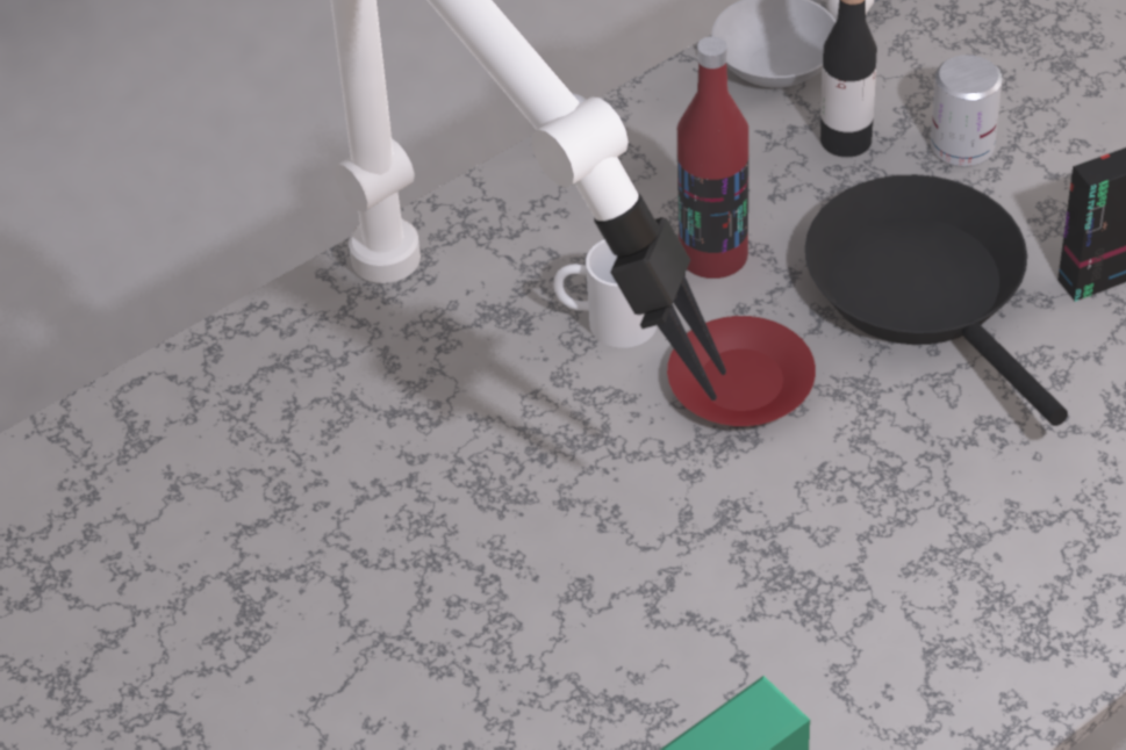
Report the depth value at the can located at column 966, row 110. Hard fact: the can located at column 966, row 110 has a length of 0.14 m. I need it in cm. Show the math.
True span ≈ 14.0 cm, as given
Endpoints: (961, 165), (970, 54)
Apparent span = sqrt((970 - 961)^2 + (165 - 54)^2) = 111 px
Focal length ≈ 2590 px
Depth = focal length * true span / apparent span = 2590 * 14.0 / 111 = 326.7 cm
